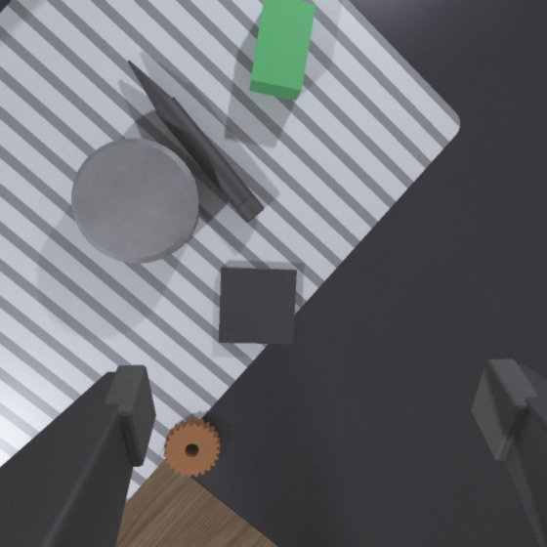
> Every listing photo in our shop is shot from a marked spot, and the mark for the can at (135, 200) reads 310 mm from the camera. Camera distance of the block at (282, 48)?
About 320 mm.
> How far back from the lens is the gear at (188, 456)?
About 356 mm.
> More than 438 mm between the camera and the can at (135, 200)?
No.
